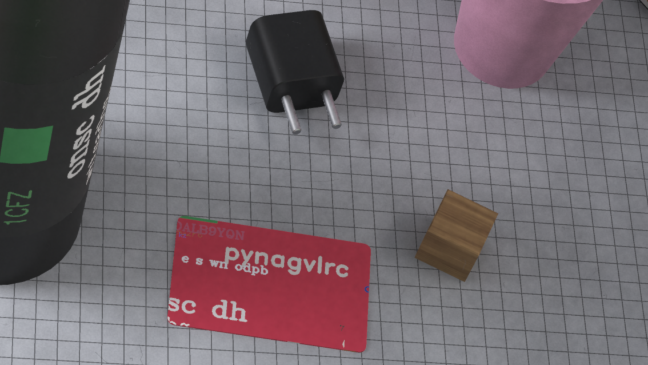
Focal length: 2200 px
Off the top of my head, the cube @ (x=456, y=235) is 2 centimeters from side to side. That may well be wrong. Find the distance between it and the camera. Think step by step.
Physical span ≈ 2.4 cm
Opposite edges: (430, 223), (481, 247)
Span in pixels = sqrt((481 - 430)^2 + (247 - 223)^2) = 56 px
Depth = focal length * physical span / span in pixels = 2200 * 2.4 / 56 = 94.3 cm
